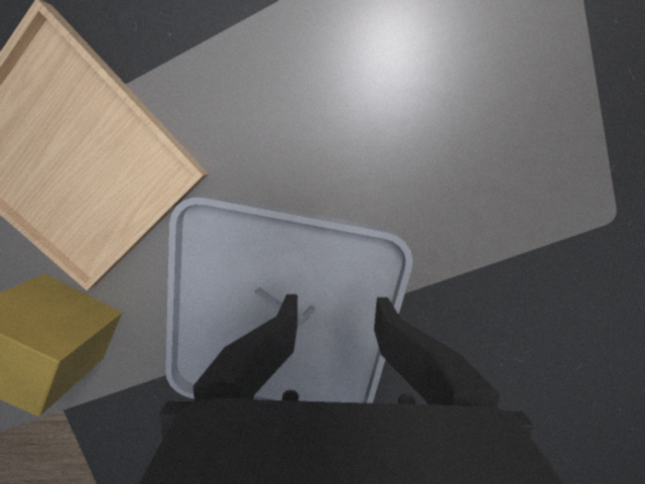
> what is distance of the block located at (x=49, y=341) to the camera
222 mm.
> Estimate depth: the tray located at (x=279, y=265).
252 mm.
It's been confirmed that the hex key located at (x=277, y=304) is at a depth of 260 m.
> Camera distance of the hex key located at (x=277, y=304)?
About 256 mm, going by the photo. Is 260 m a typo?
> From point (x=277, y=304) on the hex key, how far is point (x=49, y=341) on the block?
163 mm.
